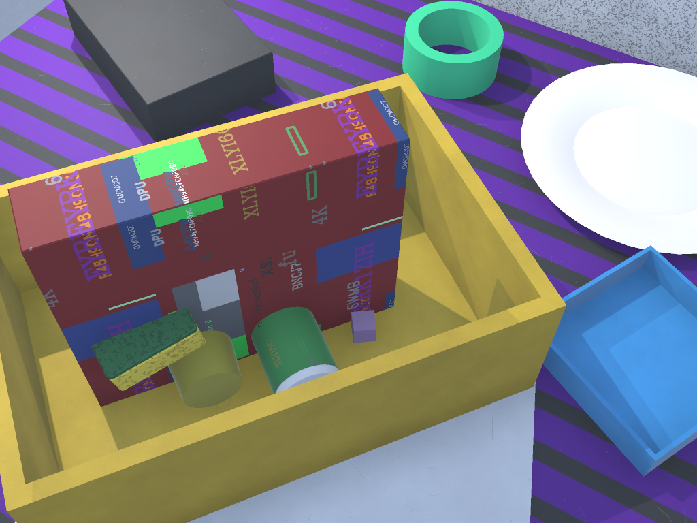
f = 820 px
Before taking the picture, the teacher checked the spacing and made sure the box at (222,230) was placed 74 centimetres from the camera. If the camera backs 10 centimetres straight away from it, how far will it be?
84 centimetres.
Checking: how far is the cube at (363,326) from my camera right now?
92.1 centimetres.
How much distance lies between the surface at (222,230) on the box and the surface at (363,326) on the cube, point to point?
24.5 centimetres.
